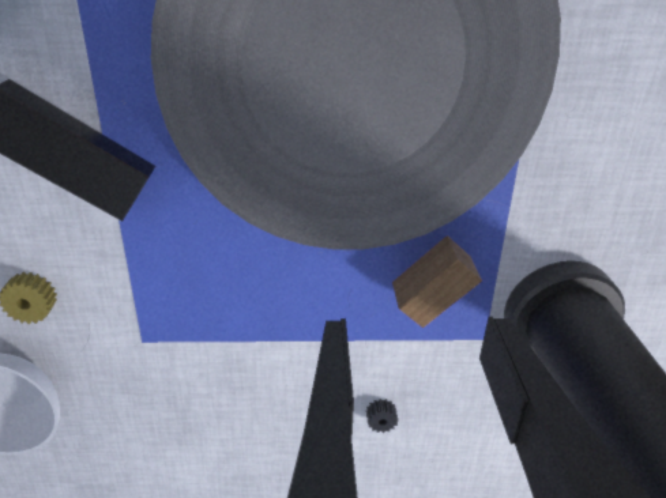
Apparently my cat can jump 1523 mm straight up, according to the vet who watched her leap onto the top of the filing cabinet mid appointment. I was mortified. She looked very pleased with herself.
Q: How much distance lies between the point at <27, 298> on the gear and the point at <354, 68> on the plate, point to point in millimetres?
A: 302 mm
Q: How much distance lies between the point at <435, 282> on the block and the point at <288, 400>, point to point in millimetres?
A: 194 mm
